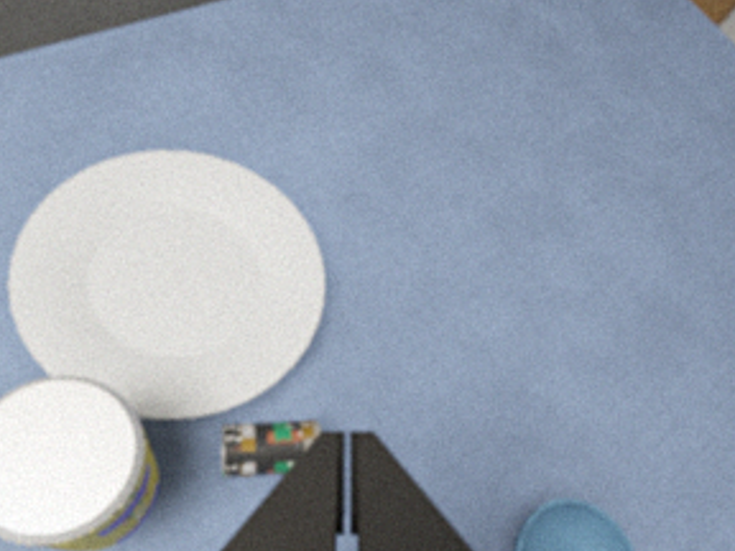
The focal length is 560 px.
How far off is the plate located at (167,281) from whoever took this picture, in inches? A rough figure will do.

Looks like 16 inches.

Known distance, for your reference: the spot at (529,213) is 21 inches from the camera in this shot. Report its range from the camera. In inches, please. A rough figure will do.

No need to estimate: it's 21 inches.

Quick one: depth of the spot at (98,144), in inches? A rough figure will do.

18 inches.

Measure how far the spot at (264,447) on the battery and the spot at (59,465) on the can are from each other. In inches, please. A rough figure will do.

I get 5 inches.

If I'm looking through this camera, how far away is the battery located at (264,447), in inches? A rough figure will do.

13 inches.

